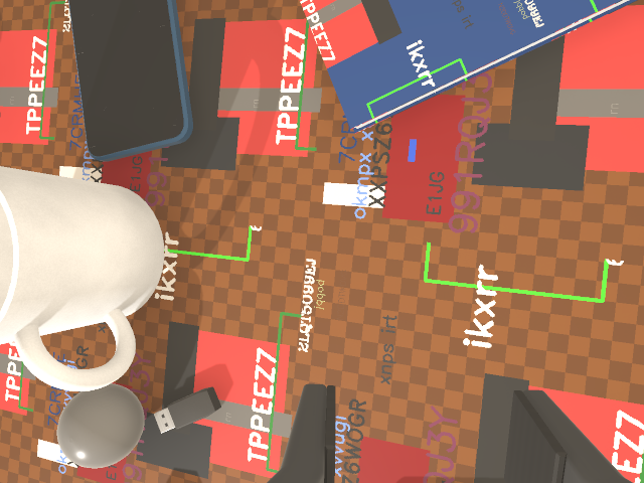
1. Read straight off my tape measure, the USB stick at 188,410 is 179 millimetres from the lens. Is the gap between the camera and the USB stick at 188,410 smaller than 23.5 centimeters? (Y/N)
Y
